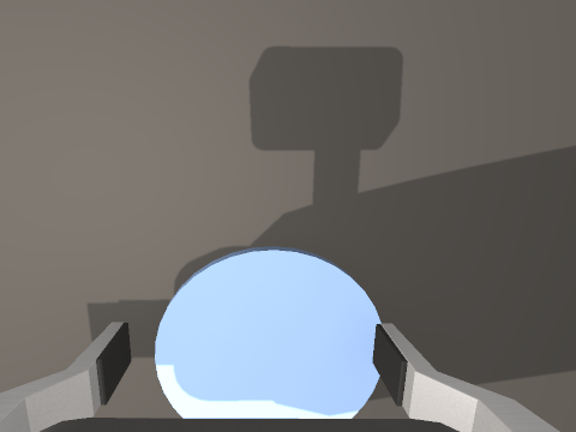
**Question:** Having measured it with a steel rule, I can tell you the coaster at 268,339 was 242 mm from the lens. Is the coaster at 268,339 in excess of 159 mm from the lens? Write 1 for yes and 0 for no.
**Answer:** 1

